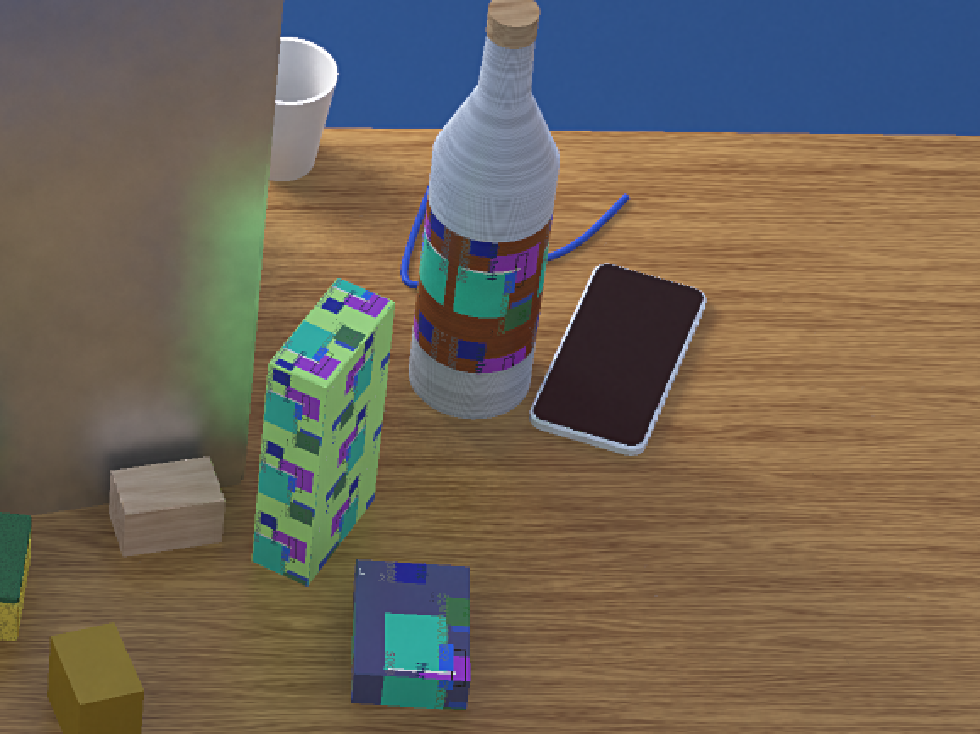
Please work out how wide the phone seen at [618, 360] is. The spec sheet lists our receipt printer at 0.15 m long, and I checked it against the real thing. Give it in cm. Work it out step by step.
Depth ~ 315.9 cm
Edge pixels: (563, 336), (672, 382)
Apparent size = sqrt((672 - 563)**2 + (382 - 336)**2) = 118 px
Focal length ~ 5080 px
Physical size = depth * apparent size / focal length = 315.9 * 118 / 5080 = 7.3 cm
